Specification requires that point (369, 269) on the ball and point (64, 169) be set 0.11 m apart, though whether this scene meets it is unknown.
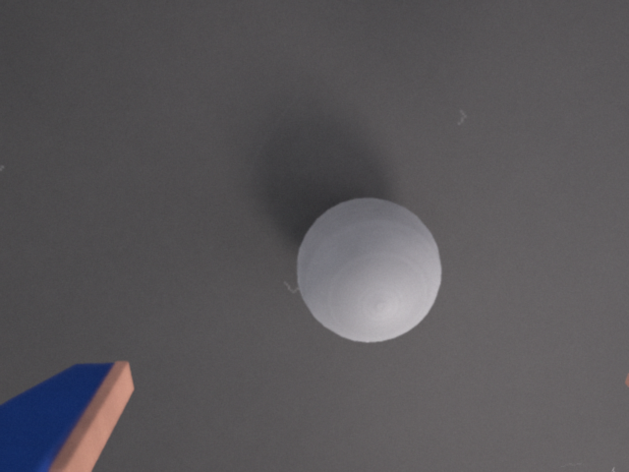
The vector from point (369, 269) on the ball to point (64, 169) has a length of 0.09 m.
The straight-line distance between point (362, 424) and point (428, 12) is 0.15 m.
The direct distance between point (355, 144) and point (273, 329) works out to 0.07 m.
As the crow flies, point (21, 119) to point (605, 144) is 0.17 m.
